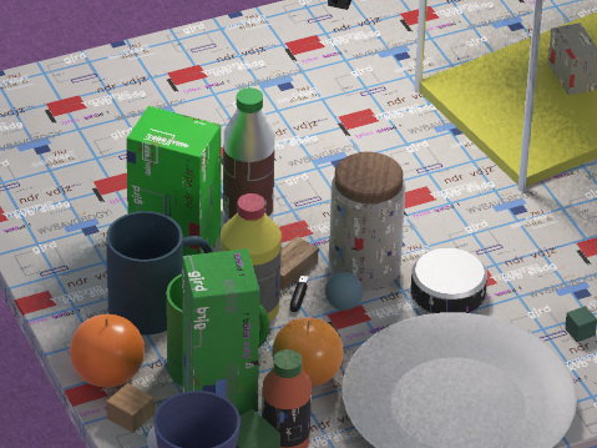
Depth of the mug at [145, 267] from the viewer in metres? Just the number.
3.33

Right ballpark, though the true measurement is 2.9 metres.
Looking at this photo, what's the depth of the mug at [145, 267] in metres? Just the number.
2.9

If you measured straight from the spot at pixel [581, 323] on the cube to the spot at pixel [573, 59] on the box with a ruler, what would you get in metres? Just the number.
0.37

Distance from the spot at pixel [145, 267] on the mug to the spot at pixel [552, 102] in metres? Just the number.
0.55

